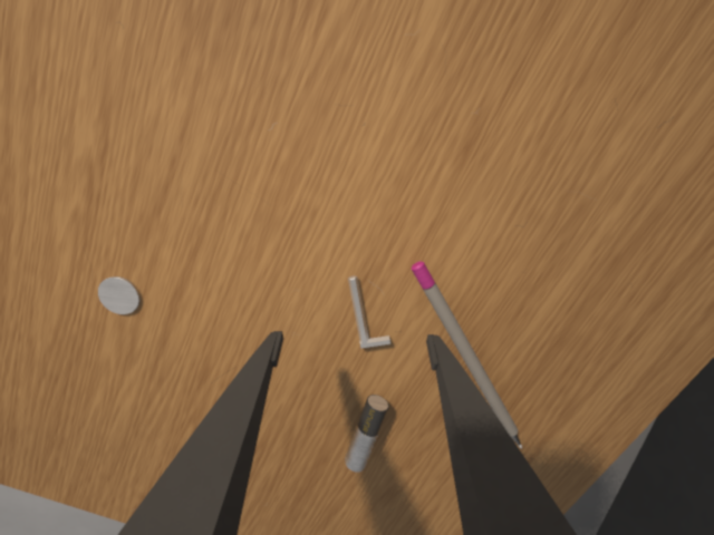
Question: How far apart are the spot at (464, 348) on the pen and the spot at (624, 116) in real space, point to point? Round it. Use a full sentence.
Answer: The straight-line distance between the spot at (464, 348) on the pen and the spot at (624, 116) is 14 cm.

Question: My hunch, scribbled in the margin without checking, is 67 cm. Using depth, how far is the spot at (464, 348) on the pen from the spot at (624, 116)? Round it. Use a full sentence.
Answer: As the crow flies, the spot at (464, 348) on the pen to the spot at (624, 116) is 14 cm.

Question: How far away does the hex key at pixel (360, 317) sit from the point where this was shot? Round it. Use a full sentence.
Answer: Seen from the camera, the hex key at pixel (360, 317) lies at a depth of 17 cm.

